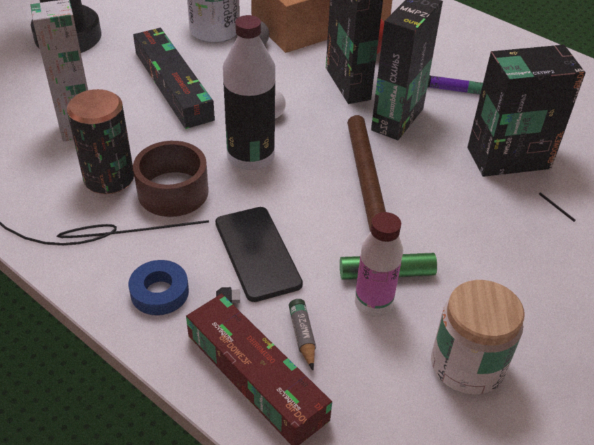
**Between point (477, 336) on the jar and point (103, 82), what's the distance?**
71 cm.

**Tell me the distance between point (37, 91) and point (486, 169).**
65.7 cm.

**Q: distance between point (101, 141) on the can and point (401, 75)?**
39.2 cm.

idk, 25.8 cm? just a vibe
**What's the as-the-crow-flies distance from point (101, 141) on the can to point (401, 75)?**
39.2 cm.

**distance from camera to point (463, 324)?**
74 cm.

